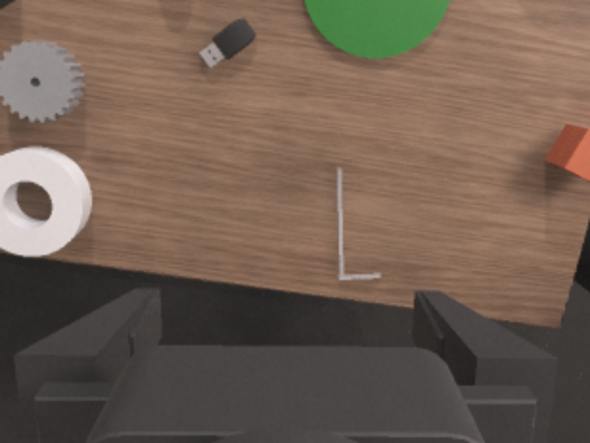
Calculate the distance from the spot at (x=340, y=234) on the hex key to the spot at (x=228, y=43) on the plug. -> Approximately 5.9 inches.
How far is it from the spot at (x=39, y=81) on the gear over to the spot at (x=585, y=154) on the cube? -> Straight line: 13.9 inches.
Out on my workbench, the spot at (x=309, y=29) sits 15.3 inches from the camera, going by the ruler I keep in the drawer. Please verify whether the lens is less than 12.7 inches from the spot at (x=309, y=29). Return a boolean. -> False
